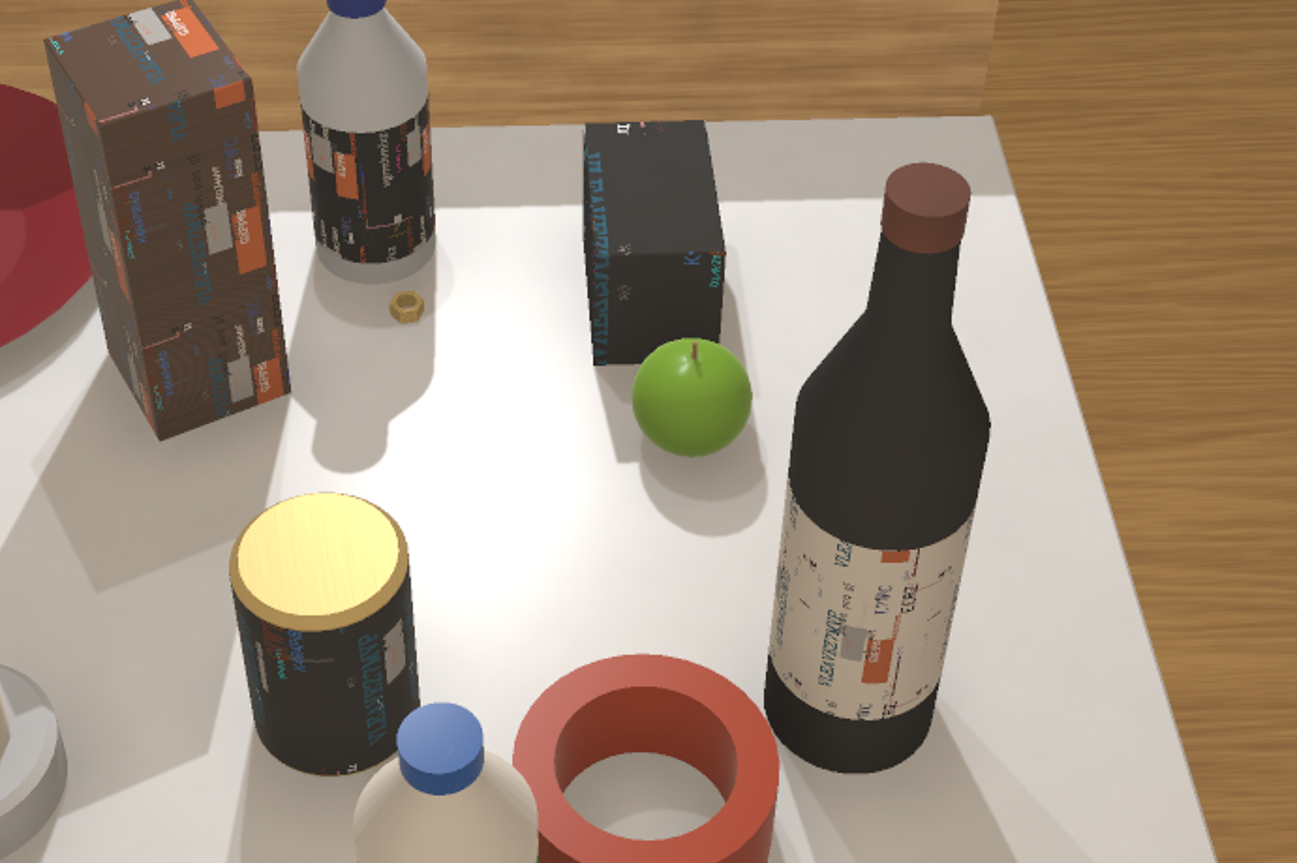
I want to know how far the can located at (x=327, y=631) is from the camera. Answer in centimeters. 84.3
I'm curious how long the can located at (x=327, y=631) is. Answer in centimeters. 12.6
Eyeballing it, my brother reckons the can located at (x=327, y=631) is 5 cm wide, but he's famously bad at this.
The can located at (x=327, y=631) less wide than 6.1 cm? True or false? False.
